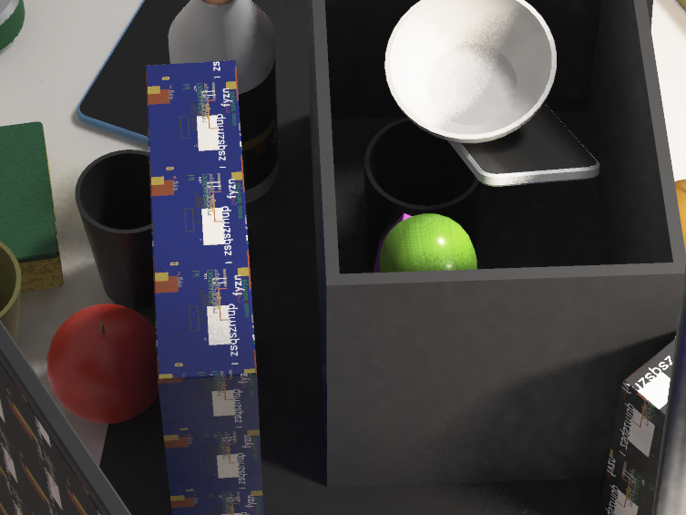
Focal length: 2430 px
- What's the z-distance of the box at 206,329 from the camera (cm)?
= 126
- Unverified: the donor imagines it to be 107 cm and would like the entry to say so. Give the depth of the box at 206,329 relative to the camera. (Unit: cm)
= 126
